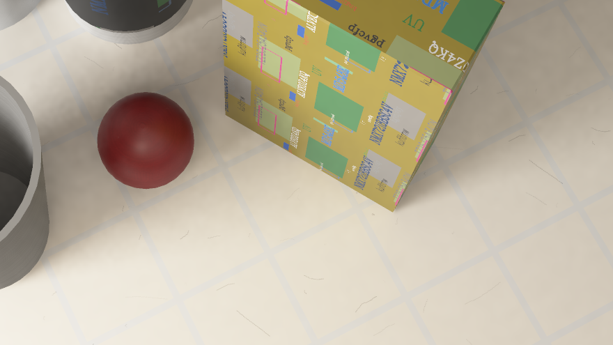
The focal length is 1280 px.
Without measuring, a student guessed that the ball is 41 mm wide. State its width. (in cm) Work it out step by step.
Distance from the camera ≈ 56.9 cm
Edge pixels: (111, 174), (179, 106)
Apparent size = √((179 - 111)² + (174 - 106)²) = 96 px
Actual size = distance from the camera · apparent size / focal length = 56.9 · 96 / 1280 = 4.3 cm
